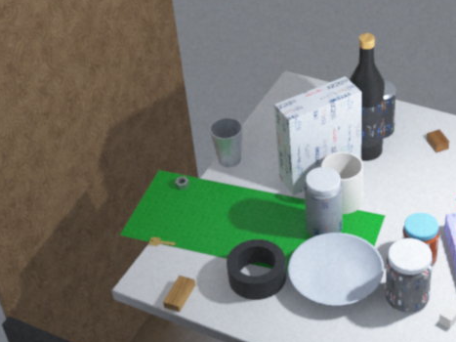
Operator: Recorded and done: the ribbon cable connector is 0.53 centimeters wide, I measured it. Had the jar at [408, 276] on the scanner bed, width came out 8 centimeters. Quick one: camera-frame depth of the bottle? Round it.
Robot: about 201 centimeters
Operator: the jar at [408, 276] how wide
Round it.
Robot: 8 centimeters
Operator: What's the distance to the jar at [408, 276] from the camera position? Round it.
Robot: about 175 centimeters
